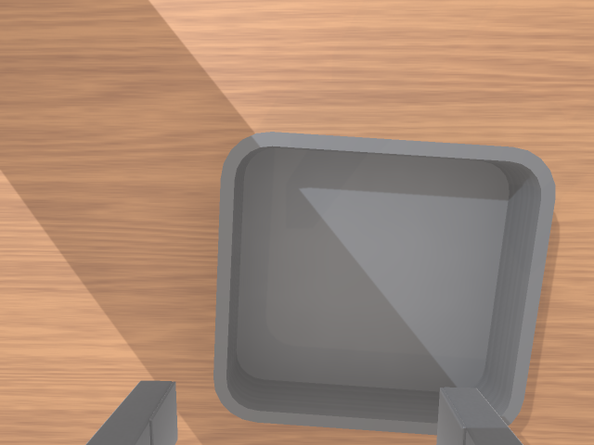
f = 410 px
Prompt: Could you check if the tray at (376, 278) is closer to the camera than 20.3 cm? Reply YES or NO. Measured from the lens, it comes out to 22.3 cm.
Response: NO

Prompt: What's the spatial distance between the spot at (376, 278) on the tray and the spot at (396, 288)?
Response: 1.3 cm

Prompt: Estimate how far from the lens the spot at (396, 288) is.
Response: 22.4 cm

